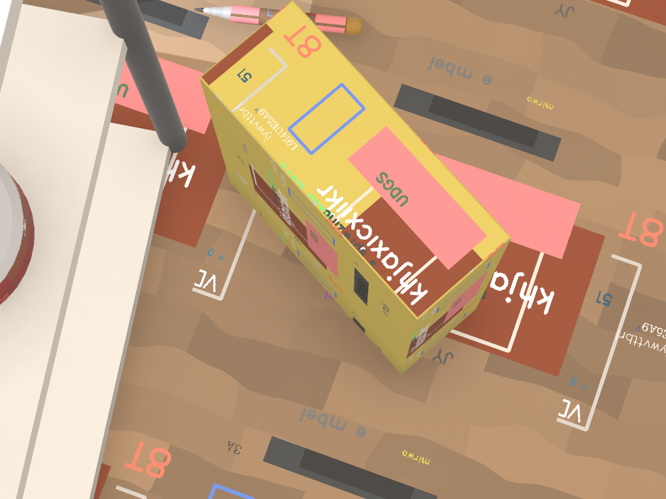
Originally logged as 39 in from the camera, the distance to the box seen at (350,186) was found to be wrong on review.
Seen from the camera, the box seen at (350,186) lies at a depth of 29.7 in.
